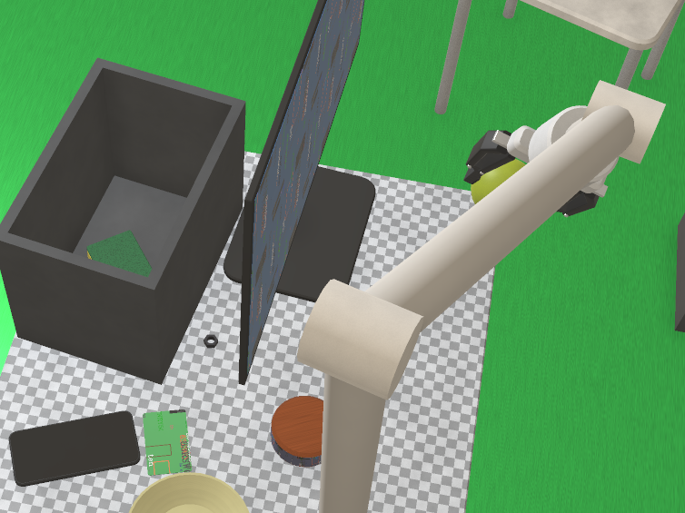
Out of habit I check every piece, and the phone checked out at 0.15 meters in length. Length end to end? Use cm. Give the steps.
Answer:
Actual size = 15.0 cm, as given
So the length is 15.0 cm.
